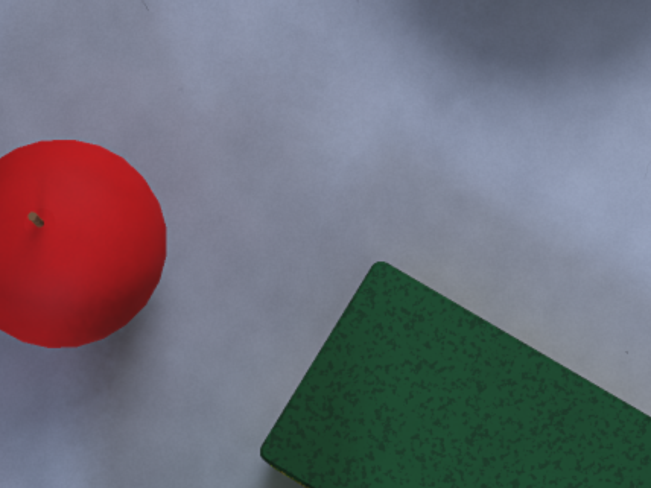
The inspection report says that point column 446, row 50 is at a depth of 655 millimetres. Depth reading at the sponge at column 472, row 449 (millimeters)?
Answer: The z-distance from the camera to the sponge at column 472, row 449 is 599 millimetres.
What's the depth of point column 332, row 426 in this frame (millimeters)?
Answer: The depth of point column 332, row 426 is 604 millimetres.
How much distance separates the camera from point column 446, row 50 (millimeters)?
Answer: Point column 446, row 50 is at a depth of 655 millimetres.
